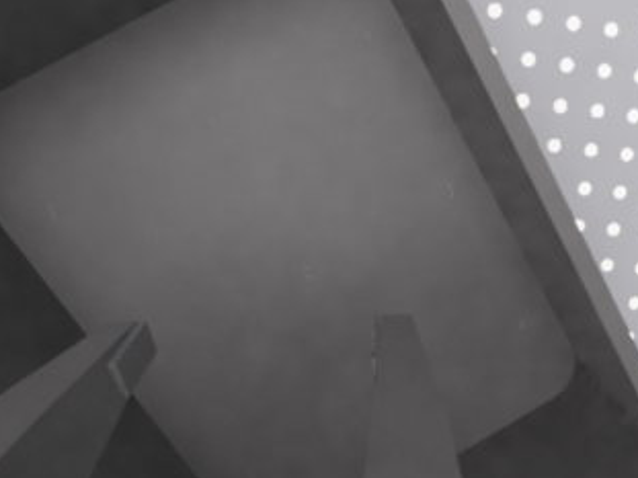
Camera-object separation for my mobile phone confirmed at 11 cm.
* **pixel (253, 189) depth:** 23.5 cm.
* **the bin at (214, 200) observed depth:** 23.8 cm.
